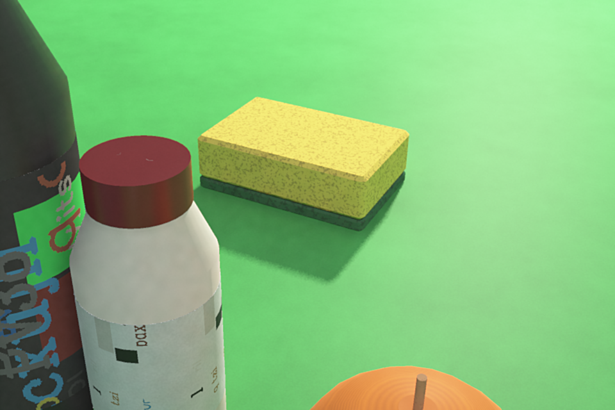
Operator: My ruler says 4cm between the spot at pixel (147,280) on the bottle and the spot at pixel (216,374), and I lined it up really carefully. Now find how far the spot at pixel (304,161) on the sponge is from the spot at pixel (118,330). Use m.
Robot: 0.138 meters
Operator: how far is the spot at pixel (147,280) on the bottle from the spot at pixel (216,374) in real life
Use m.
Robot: 0.04 meters
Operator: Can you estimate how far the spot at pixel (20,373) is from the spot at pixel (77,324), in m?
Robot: 0.018 meters
